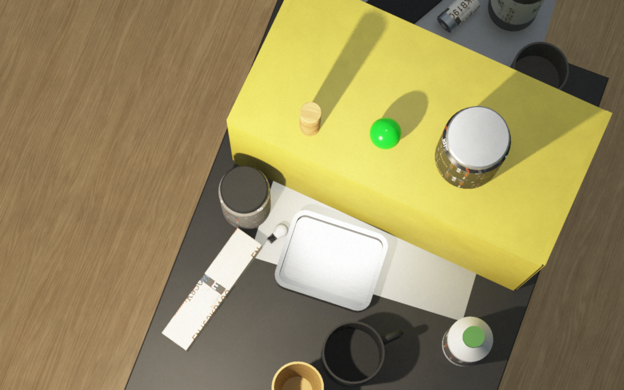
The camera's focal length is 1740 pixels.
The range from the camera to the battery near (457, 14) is 2.62 metres.
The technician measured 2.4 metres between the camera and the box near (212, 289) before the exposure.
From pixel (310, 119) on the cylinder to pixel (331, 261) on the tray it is 0.38 metres.
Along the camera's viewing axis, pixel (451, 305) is 2.44 metres out.
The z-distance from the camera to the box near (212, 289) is 2.4 metres.
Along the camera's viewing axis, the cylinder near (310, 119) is 2.12 metres out.
